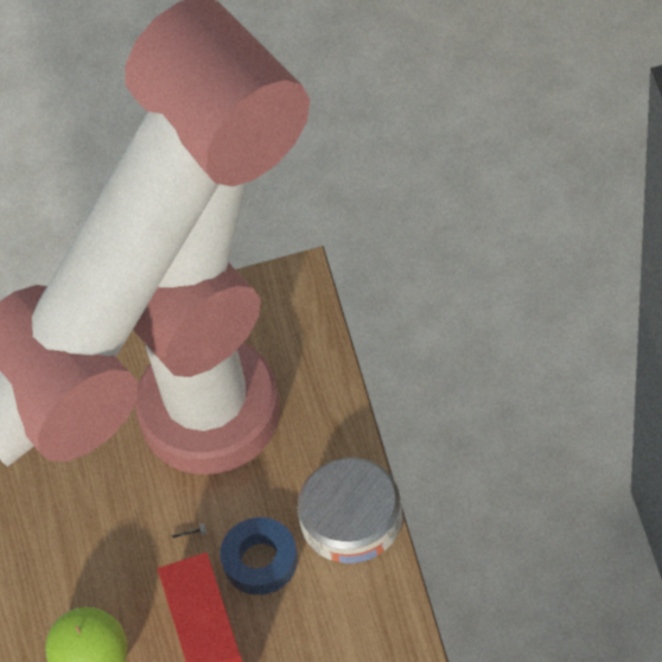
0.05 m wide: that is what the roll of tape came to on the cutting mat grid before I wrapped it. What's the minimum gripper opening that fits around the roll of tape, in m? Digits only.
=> 0.05
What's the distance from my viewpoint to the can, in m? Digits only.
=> 1.54
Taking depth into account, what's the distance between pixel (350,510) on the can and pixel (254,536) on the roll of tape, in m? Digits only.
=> 0.07
